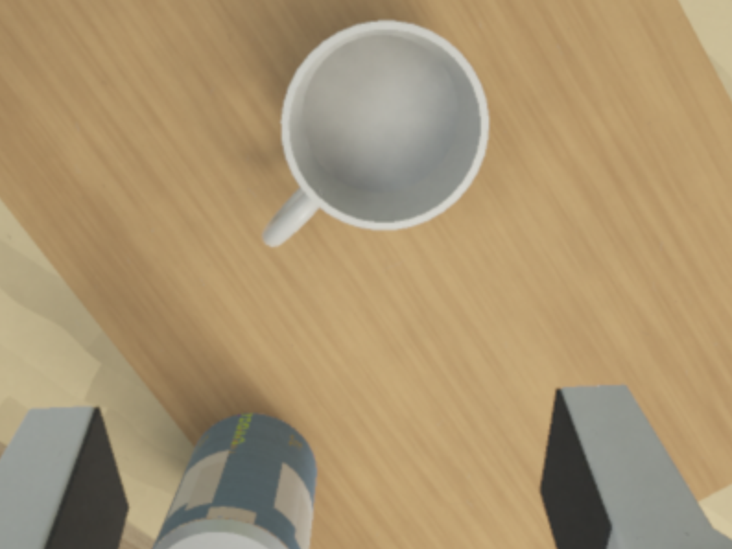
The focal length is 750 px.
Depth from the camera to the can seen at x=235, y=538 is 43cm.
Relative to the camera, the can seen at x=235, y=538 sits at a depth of 43cm.
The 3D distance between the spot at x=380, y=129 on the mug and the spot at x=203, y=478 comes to 26cm.
